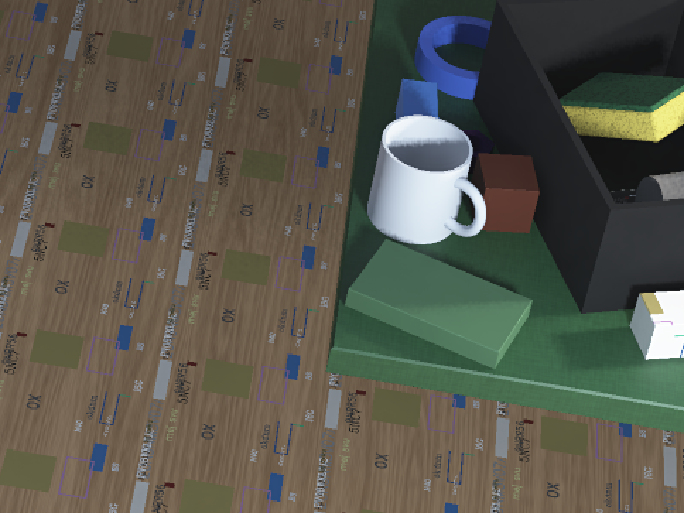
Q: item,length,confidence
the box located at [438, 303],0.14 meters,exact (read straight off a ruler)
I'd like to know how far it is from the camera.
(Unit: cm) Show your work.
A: Real size = 14.0 cm (your figure)
Endpoints: (362, 270), (515, 335)
Size in the image = sqrt((515 - 362)^2 + (335 - 270)^2) = 166 px
Focal length ≈ 2890 px
Depth = focal length * real size / size in the image = 2890 * 14.0 / 166 = 243.7 cm
